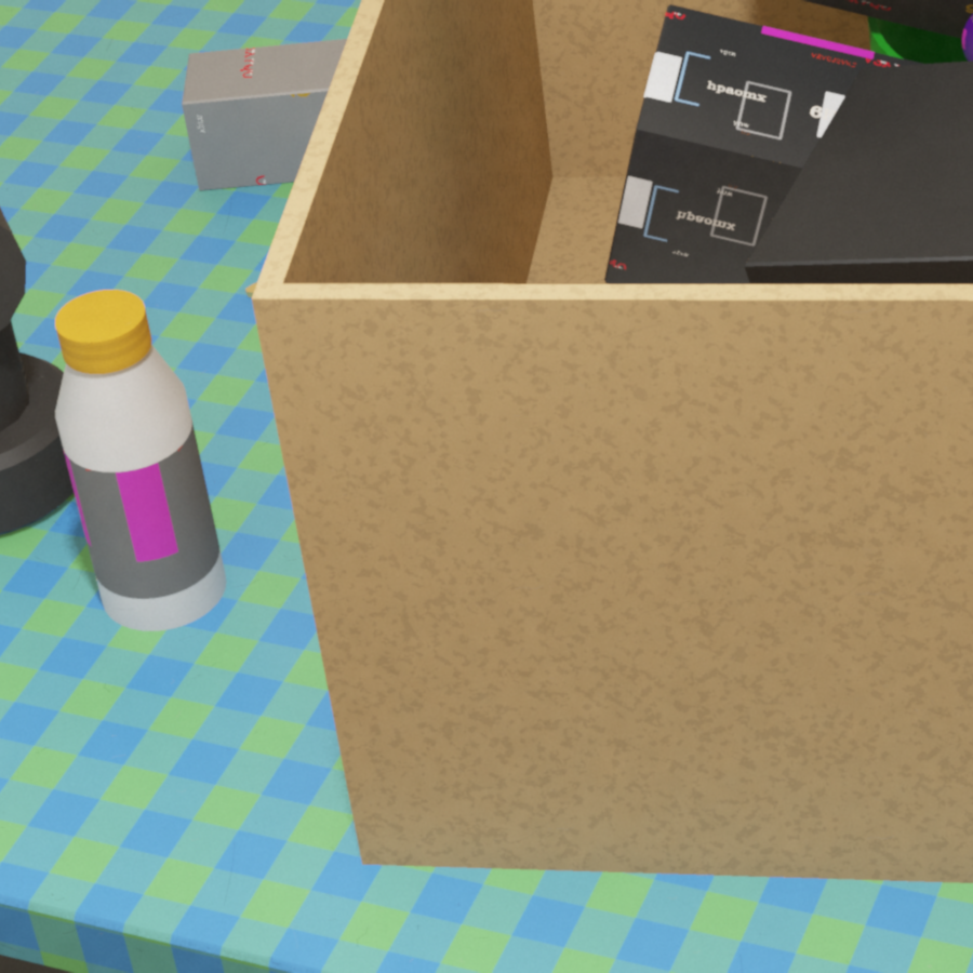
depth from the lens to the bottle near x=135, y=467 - 100 centimeters
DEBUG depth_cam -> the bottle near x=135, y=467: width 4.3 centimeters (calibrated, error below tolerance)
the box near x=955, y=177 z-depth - 86.4 centimeters
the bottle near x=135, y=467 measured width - 4.3 centimeters
